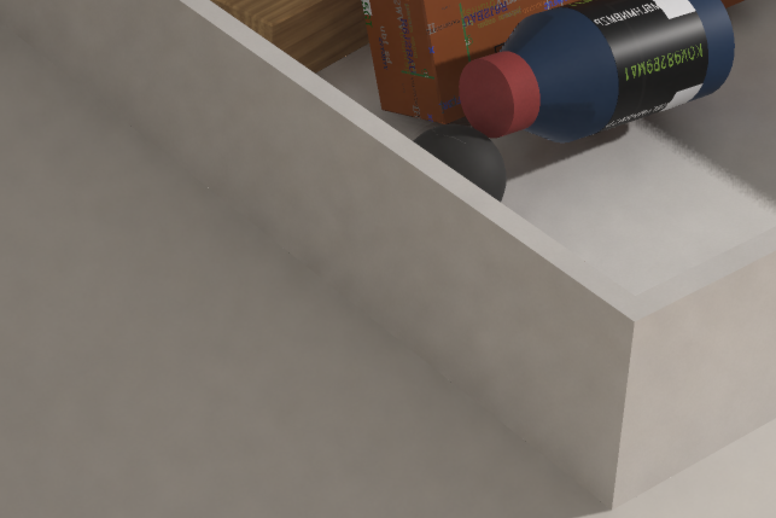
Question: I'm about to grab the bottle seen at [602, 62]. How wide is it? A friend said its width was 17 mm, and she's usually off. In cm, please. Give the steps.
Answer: Depth ≈ 79.0 cm
Edges: (575, 2), (617, 126)
Span in pixels = √((617 - 575)² + (126 - 2)²) = 131 px
Focal length ≈ 2110 px
Actual span = depth × span in pixels / focal length = 79.0 × 131 / 2110 = 4.9 cm
